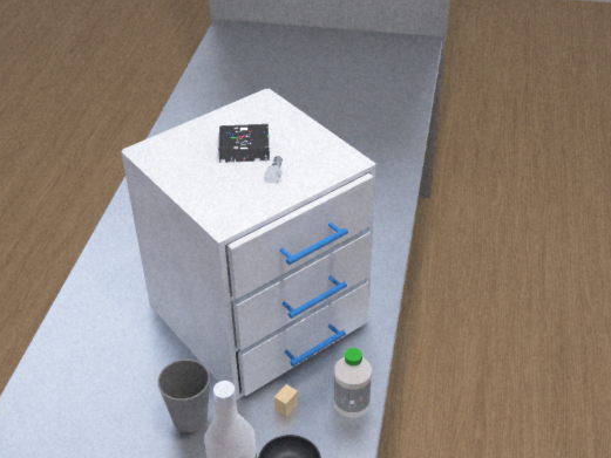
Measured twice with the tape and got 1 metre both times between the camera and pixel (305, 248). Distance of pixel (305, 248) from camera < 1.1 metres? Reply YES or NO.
YES

